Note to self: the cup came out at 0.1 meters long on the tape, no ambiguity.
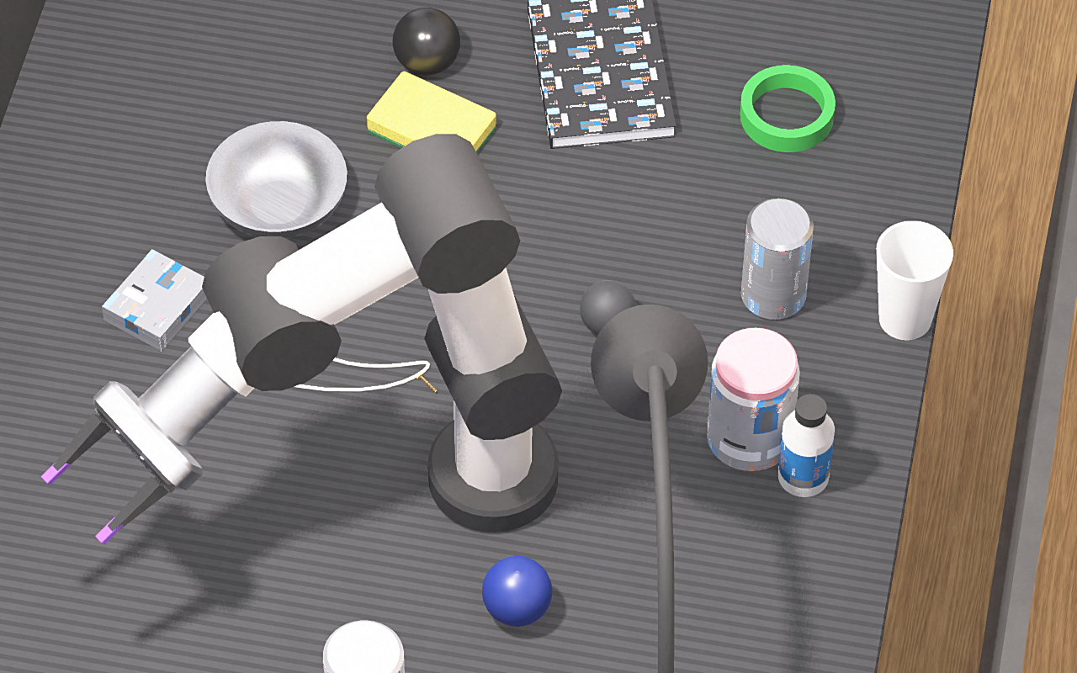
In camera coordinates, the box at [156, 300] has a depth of 3.22 meters.
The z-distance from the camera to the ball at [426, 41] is 3.35 meters.
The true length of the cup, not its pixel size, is 0.1 meters.
